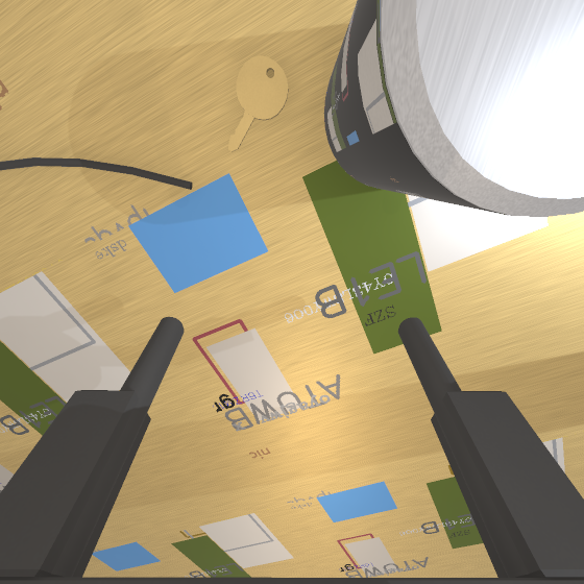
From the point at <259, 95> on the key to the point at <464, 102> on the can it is 4.7 in.
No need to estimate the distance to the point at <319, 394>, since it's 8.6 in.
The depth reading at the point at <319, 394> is 8.6 in.
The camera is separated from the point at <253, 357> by 8 in.
